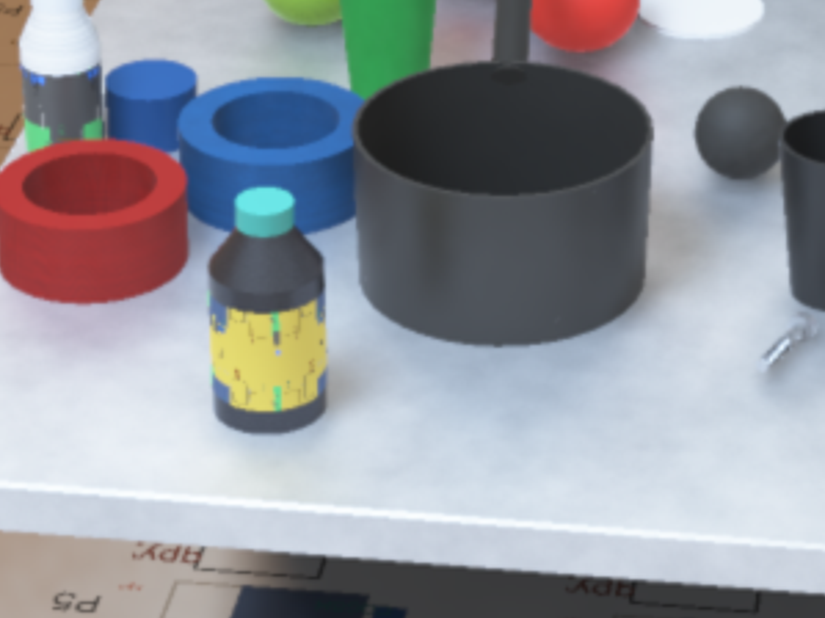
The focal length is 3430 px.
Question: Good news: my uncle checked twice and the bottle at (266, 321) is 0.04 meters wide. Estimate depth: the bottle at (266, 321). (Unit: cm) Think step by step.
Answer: Real span = 4.0 cm (your figure)
Edges: (211, 313), (324, 310)
Apparent span = sqrt((324 - 211)^2 + (313 - 310)^2) = 113 px
Distance from the camera = focal length * real span / apparent span = 3430 * 4.0 / 113 = 121.4 cm
